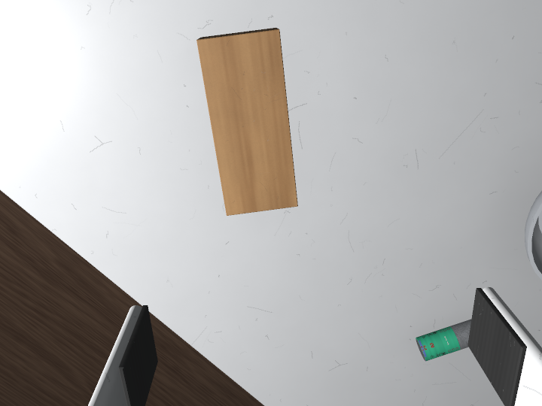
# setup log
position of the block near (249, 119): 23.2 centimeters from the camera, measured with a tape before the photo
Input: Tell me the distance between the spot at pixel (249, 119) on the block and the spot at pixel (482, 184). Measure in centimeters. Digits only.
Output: 15
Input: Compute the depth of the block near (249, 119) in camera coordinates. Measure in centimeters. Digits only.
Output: 23.2
